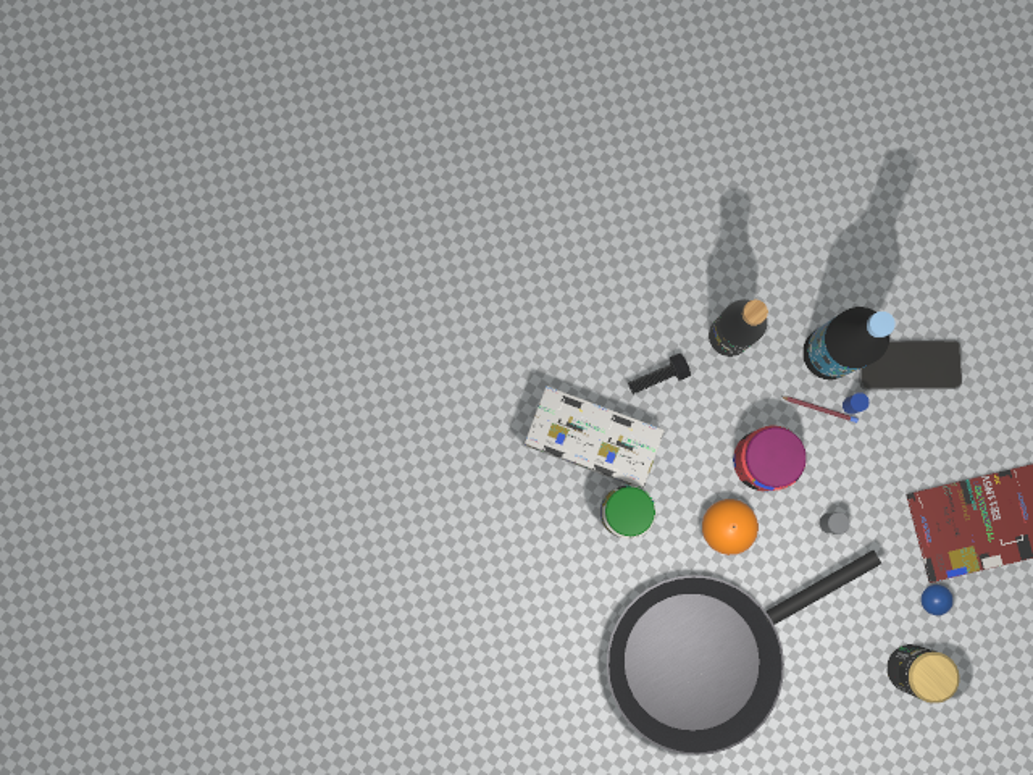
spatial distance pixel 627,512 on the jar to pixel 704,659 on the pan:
25 cm.
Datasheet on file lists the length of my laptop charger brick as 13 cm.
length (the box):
17 cm.
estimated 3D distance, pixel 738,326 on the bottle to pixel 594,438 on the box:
25 cm.
